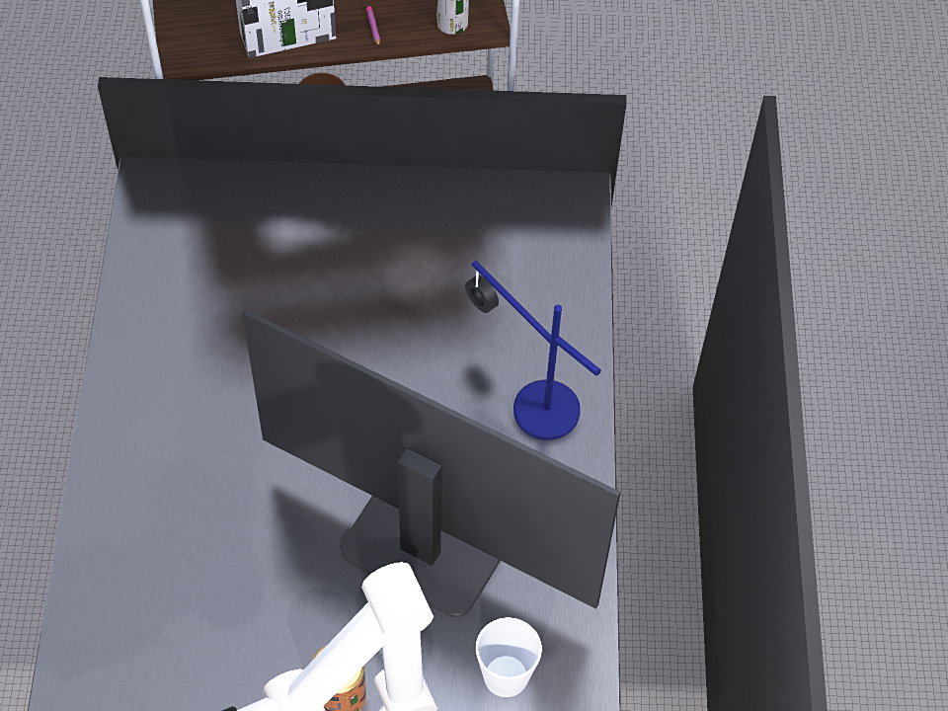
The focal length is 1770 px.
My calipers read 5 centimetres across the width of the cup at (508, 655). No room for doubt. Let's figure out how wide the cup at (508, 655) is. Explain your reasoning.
Real size ≈ 5.0 cm (your figure)
Answer: 5.0 cm
